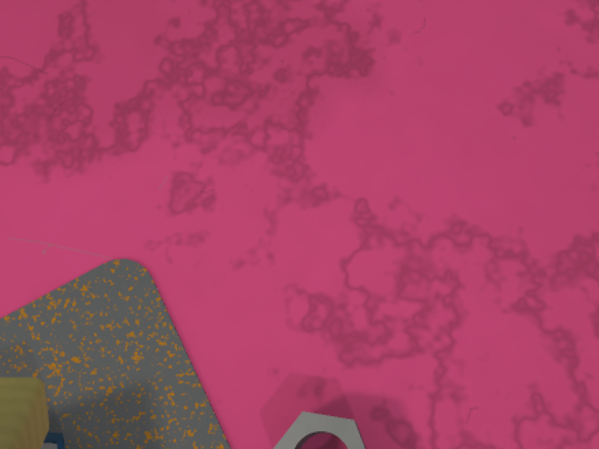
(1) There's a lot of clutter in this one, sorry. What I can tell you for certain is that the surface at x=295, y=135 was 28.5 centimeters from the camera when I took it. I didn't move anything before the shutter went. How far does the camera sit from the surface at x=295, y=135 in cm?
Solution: 28.5 centimeters
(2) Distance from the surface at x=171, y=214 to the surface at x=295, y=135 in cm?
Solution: 5.3 centimeters
